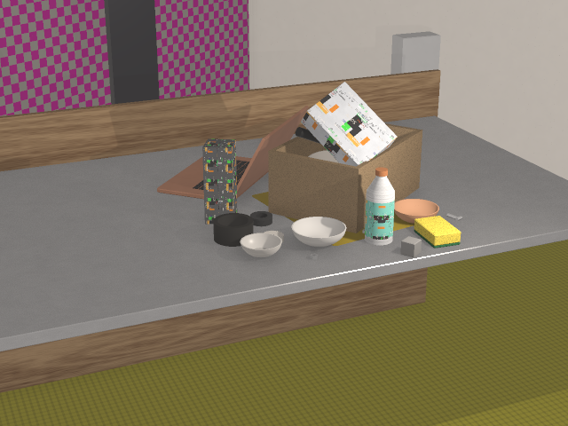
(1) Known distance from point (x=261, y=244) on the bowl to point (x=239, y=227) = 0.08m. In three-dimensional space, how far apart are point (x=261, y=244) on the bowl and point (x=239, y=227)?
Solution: 0.08m
